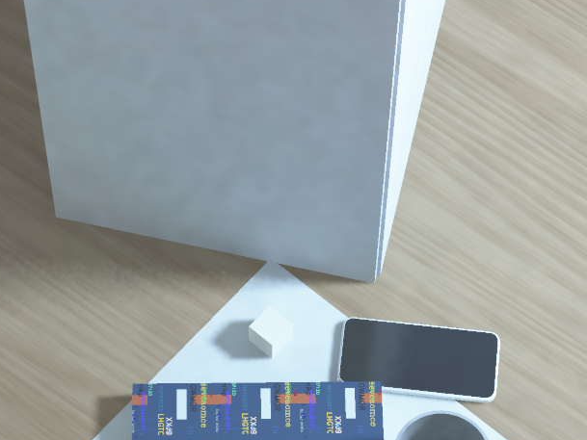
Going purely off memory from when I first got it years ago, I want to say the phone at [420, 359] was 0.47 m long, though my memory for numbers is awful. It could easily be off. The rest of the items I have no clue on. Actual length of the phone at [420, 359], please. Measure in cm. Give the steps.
Distance from the camera ≈ 229.0 cm
Endpoints: (339, 351), (497, 368)
Size in pixels = √((497 - 339)² + (368 - 351)²) = 159 px
Focal length ≈ 2470 px
Real size = distance from the camera × size in pixels / focal length = 229.0 × 159 / 2470 = 14.7 cm
